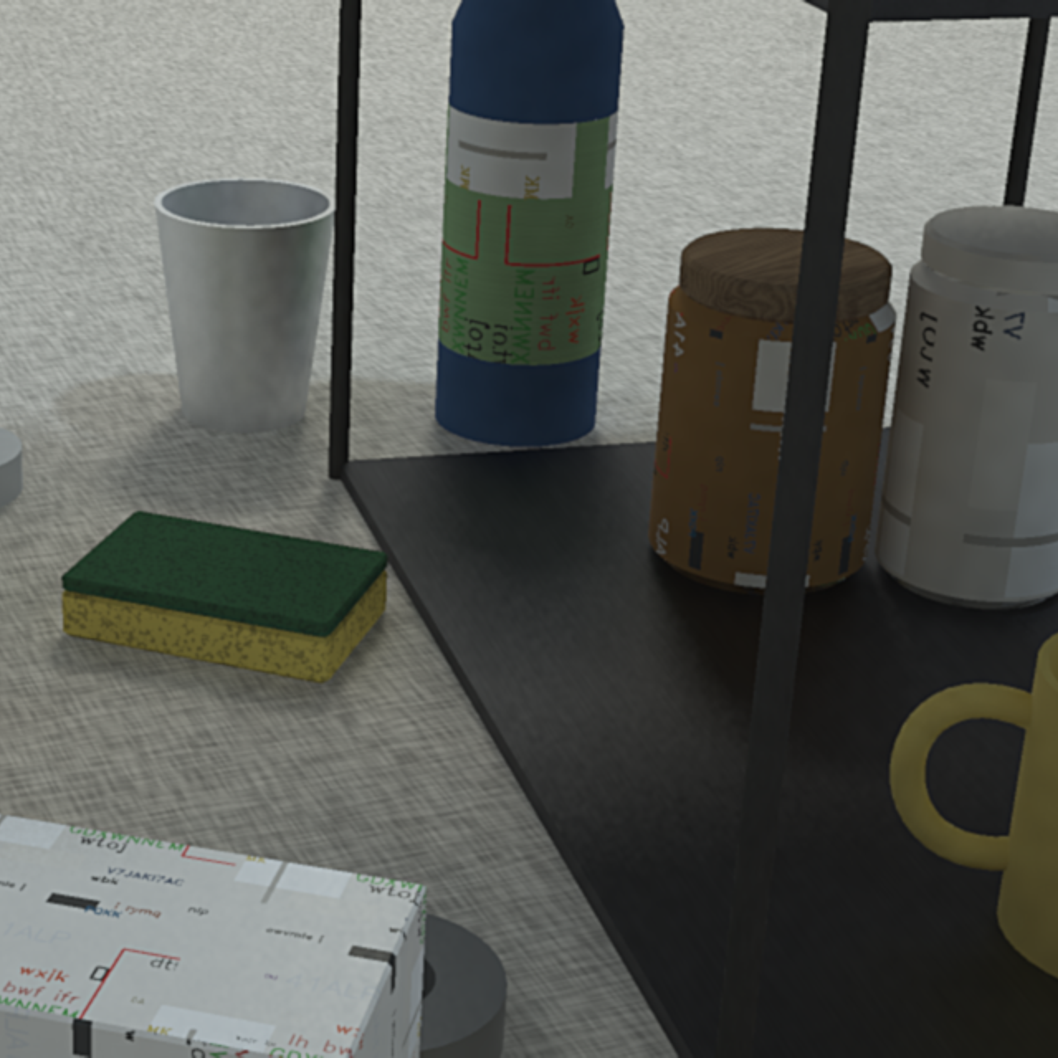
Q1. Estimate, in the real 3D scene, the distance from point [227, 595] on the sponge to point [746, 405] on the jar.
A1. 208 millimeters

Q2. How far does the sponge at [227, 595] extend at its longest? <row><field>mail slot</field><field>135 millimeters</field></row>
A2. 117 millimeters

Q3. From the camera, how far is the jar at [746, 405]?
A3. 883 millimeters

